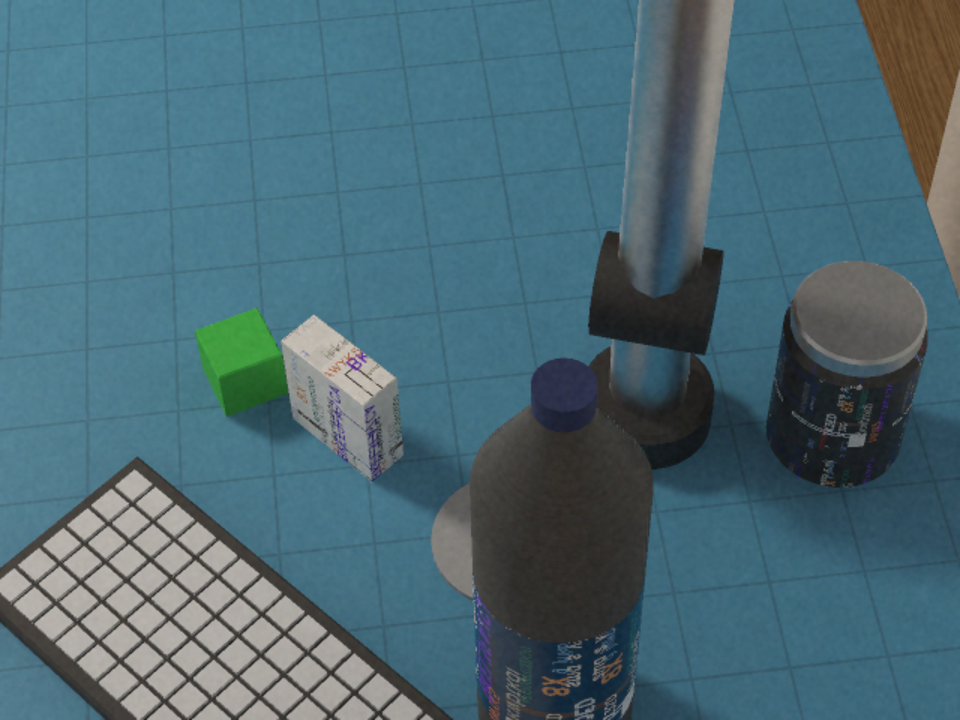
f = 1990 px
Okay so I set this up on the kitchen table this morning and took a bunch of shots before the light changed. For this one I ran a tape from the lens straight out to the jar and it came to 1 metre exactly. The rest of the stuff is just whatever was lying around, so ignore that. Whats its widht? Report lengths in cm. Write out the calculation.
Distance ~ 100.0 cm (your figure)
Endpoints: (777, 356), (914, 391)
Span in pixels = sqrt((914 - 777)**2 + (391 - 356)**2) = 141 px
True span = distance * span in pixels / focal length = 100.0 * 141 / 1990 = 7.1 cm
